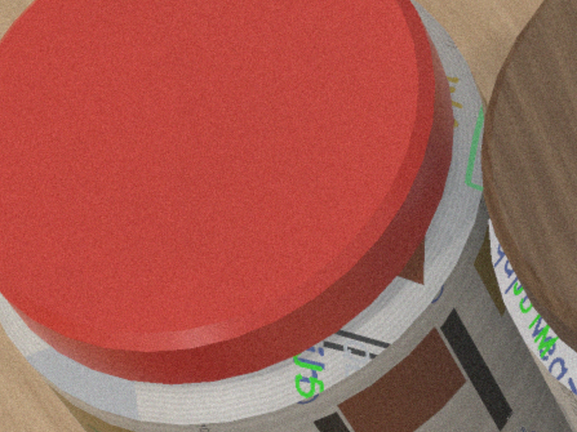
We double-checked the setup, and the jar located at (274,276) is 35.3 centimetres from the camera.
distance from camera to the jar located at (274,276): 35.3 centimetres
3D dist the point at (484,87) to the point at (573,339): 12.4 centimetres
